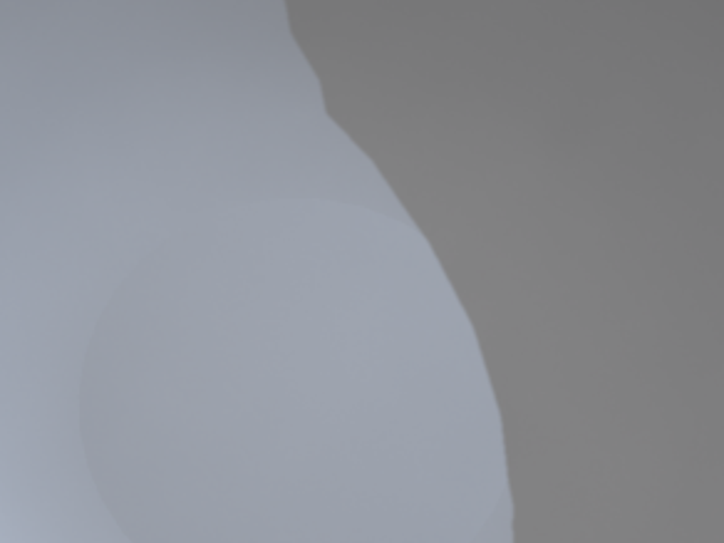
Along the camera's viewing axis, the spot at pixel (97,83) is 14.7 cm out.
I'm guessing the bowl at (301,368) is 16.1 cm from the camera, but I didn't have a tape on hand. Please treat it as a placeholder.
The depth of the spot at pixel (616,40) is 13.7 cm.
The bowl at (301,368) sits 16.3 cm from the camera.
